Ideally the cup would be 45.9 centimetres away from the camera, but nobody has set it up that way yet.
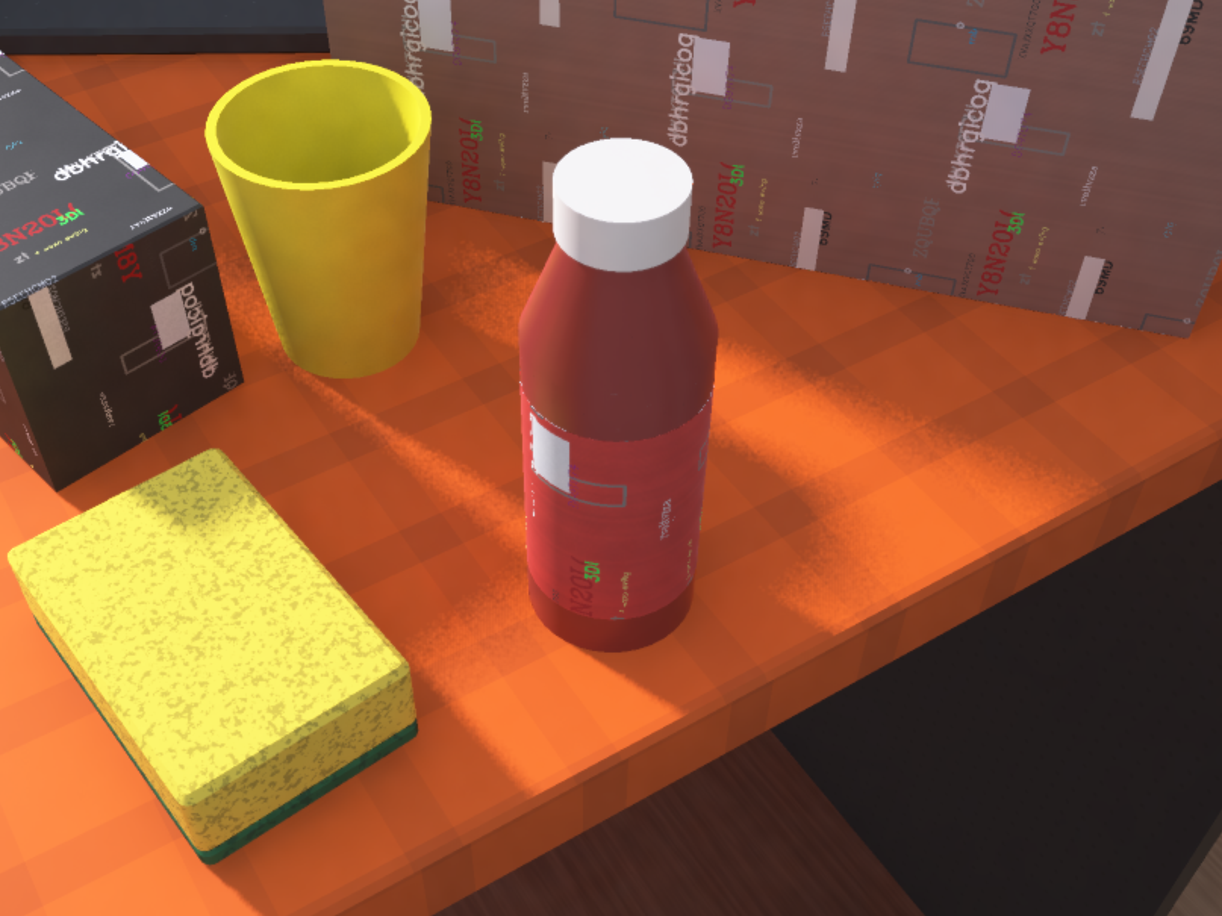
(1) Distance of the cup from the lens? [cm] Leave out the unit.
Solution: 42.7
